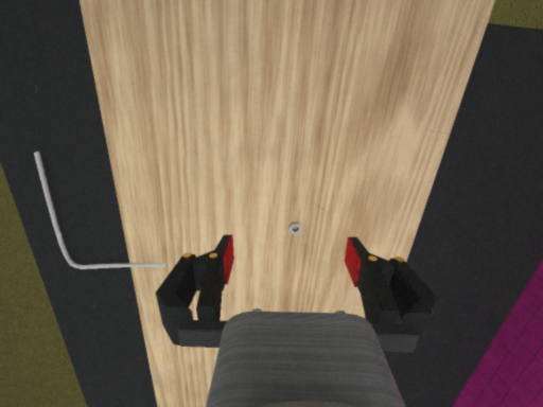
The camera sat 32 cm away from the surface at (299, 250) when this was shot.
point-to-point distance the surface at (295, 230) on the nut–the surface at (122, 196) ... 20 cm
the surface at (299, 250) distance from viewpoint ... 32 cm
